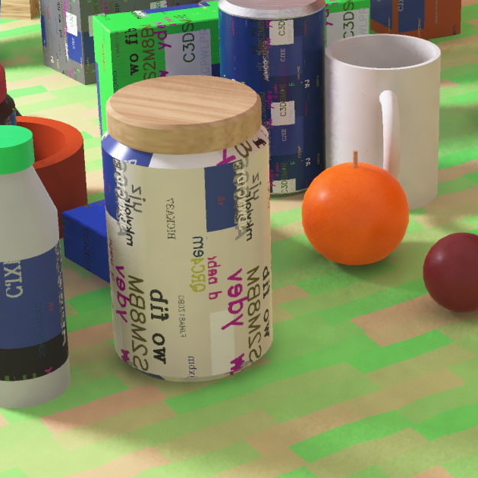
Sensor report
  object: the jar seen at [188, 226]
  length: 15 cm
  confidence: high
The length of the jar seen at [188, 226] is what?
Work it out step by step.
Actual size ≈ 15.0 cm (your figure)
There's nothing to calculate: the length is 15.0 cm.
